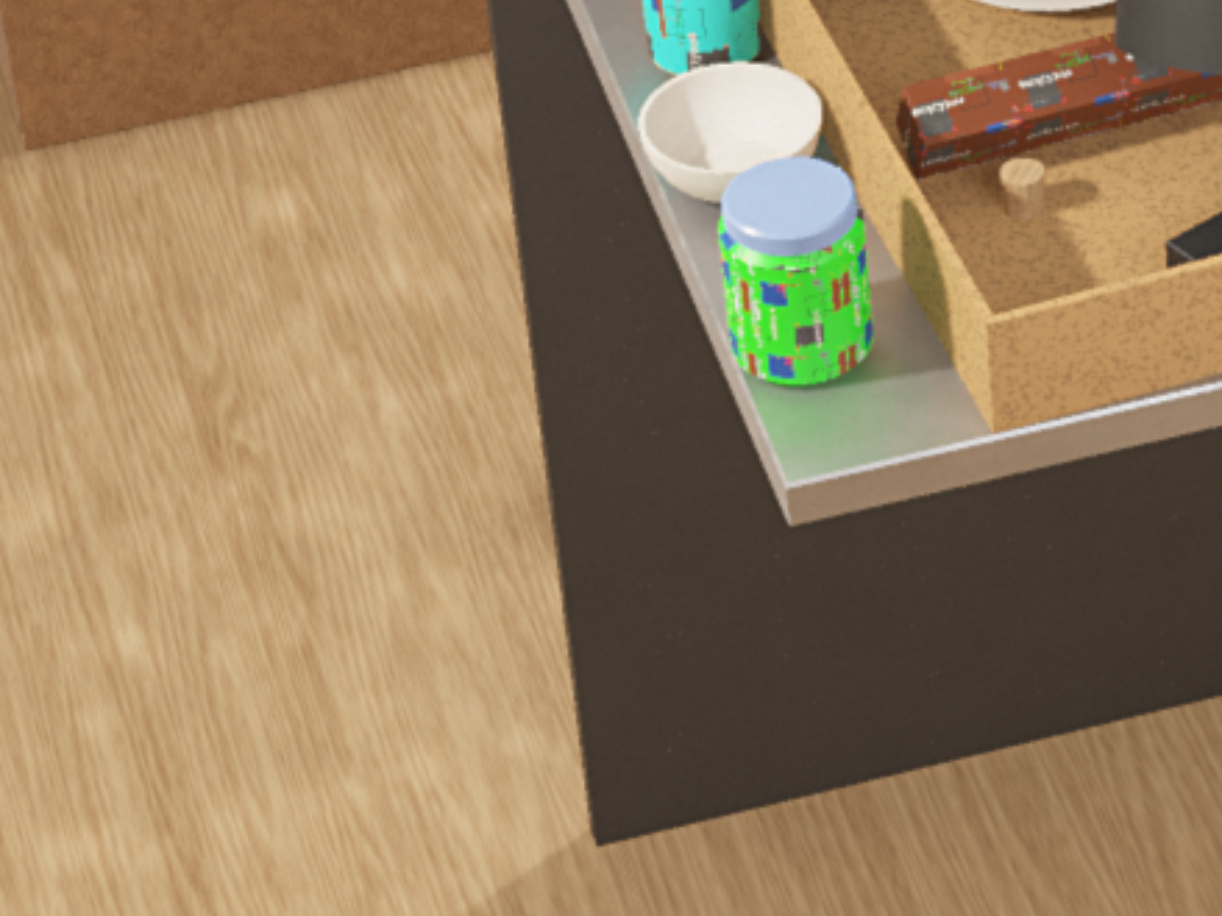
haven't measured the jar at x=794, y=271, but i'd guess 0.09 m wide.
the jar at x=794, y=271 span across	0.08 m.
